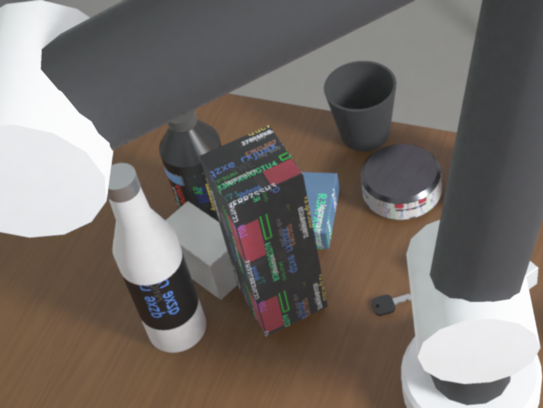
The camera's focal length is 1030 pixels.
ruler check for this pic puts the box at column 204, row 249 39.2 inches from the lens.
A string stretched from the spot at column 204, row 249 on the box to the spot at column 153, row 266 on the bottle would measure 4.3 inches.
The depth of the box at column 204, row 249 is 39.2 inches.
